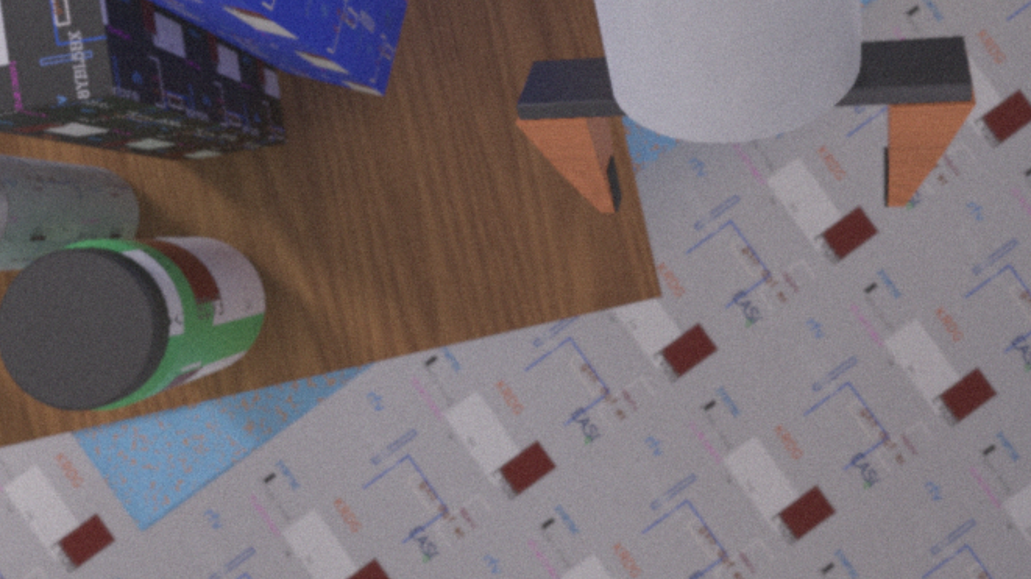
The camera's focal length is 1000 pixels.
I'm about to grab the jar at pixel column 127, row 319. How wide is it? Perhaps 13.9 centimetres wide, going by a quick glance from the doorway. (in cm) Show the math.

Distance from the camera ≈ 42.7 cm
Endpoints: (100, 241), (159, 393)
Size in pixels = sqrt((159 - 100)^2 + (393 - 241)^2) = 163 px
Real size = distance from the camera * size in pixels / focal length = 42.7 * 163 / 1000 = 7.0 cm
